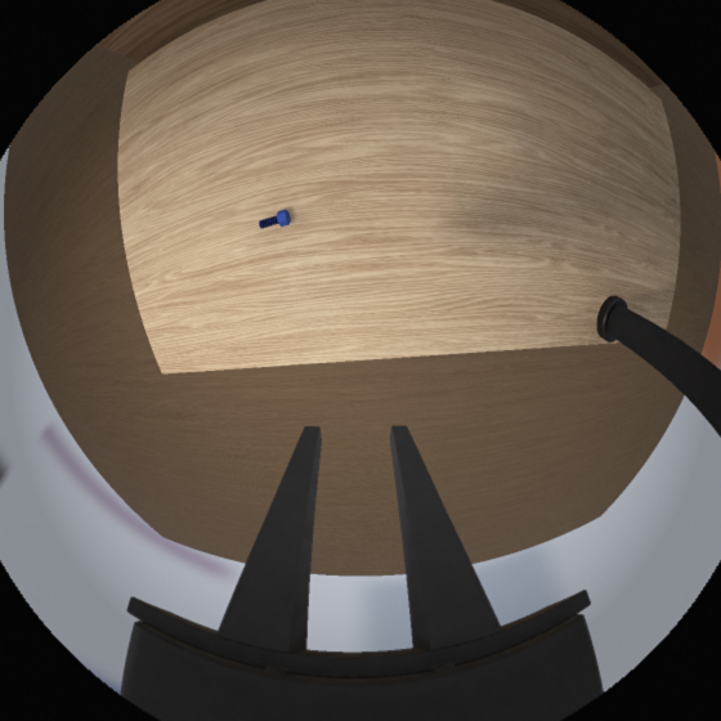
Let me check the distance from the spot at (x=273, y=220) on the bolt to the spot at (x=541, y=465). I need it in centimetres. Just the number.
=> 243.9
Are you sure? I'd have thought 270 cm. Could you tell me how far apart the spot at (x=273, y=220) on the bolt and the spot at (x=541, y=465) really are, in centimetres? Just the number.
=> 243.9
